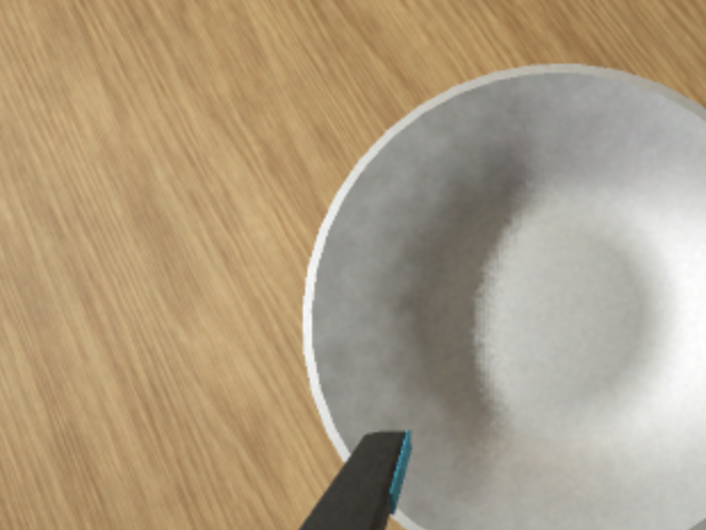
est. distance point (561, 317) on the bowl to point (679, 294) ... 1.6in
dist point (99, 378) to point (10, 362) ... 1.8in
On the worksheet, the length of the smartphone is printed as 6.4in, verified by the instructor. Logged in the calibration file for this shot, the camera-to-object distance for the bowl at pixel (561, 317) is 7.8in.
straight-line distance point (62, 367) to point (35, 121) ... 4.5in
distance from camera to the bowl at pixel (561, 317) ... 7.8in
